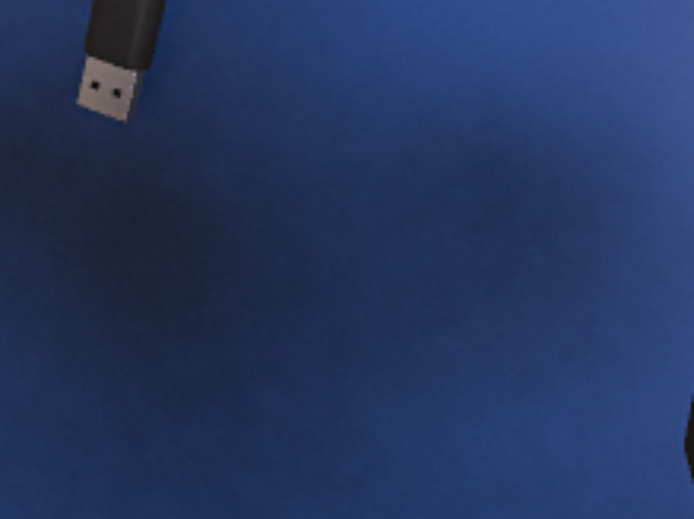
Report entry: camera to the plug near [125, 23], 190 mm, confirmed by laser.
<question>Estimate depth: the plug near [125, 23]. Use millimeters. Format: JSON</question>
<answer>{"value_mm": 190}</answer>
